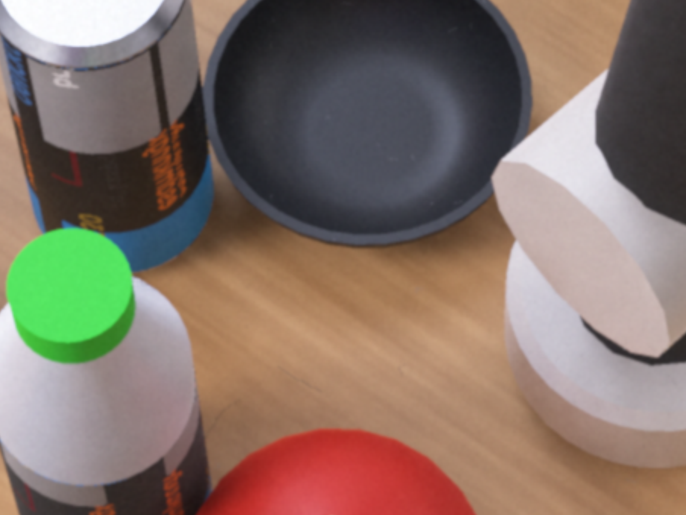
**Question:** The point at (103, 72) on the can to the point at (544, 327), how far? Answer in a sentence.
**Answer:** The point at (103, 72) on the can and the point at (544, 327) are 0.15 m apart.

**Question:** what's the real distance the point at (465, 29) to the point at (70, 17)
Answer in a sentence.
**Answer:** A string stretched from the point at (465, 29) to the point at (70, 17) would measure 0.17 m.

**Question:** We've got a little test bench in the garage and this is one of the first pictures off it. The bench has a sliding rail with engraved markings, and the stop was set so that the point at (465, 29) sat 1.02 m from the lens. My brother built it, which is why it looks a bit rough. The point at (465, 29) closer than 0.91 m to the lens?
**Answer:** no

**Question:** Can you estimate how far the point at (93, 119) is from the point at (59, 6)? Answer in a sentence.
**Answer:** The 3D distance between the point at (59, 6) and the point at (93, 119) comes to 0.04 m.

